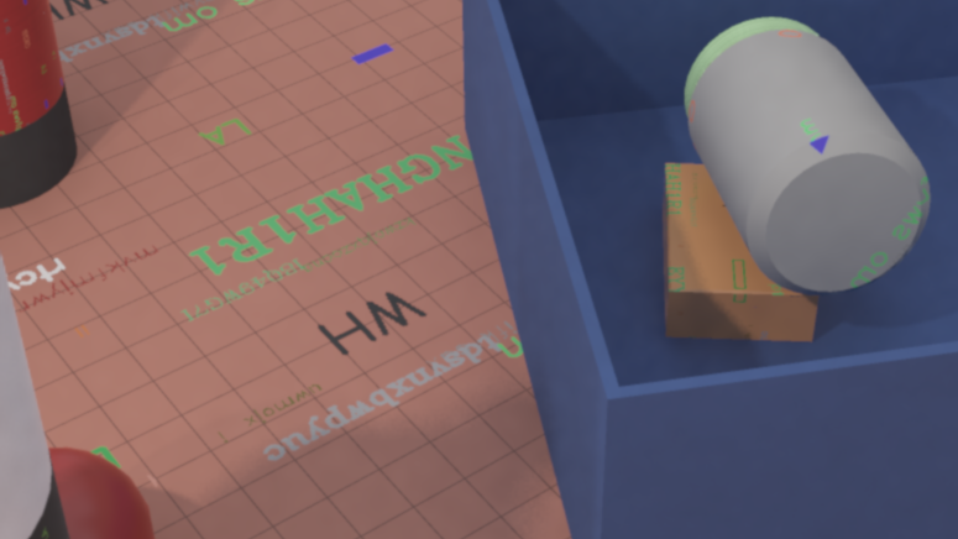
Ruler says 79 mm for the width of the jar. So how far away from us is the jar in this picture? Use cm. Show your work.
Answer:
Real span ≈ 7.9 cm (as stated)
Opposite edges: (723, 202), (880, 107)
Span in pixels = √((880 - 723)² + (202 - 107)²) = 184 px
Focal length ≈ 1800 px
Depth = focal length · real span / span in pixels = 1800 · 7.9 / 184 = 77.3 cm
